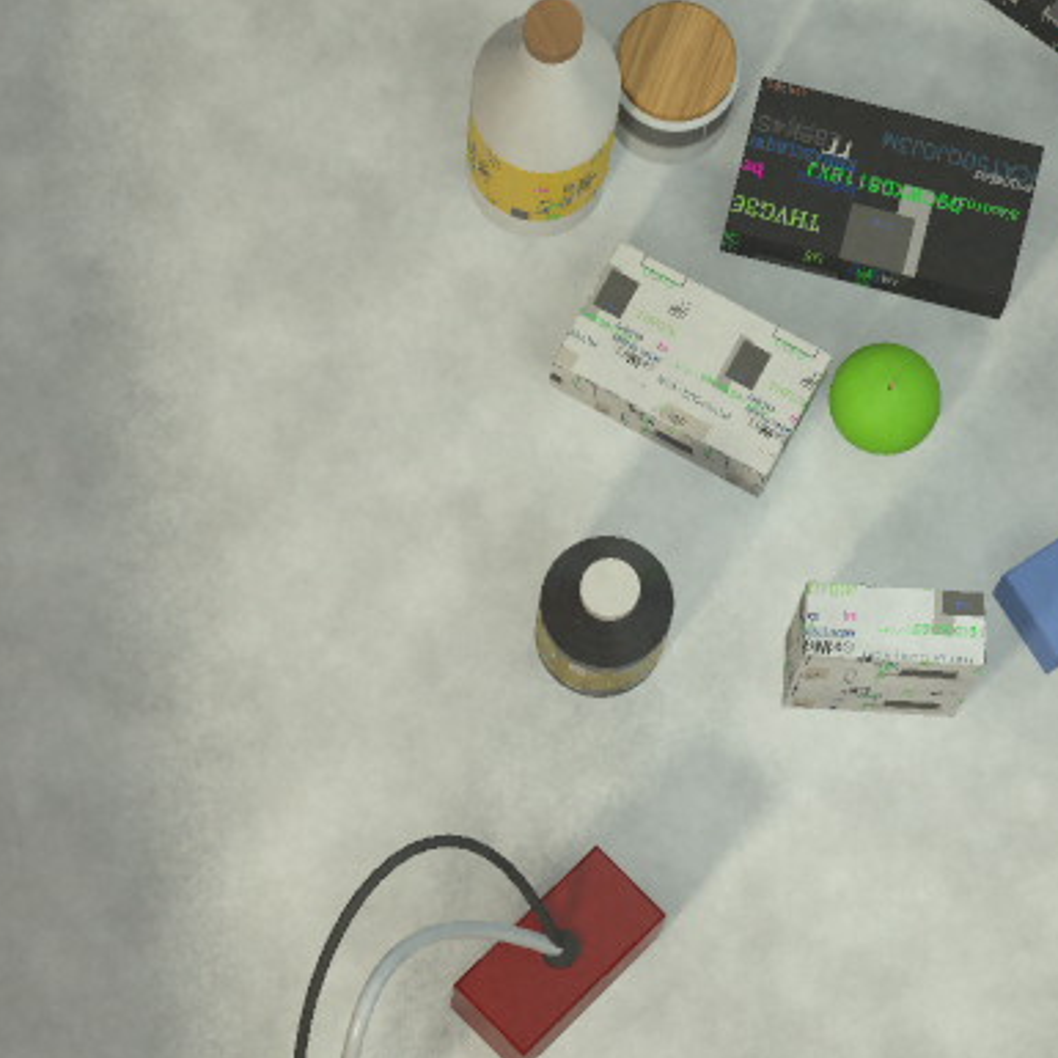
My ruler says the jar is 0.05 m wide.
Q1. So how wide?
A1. 0.05 m

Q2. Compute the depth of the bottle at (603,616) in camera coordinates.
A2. 2.68 m

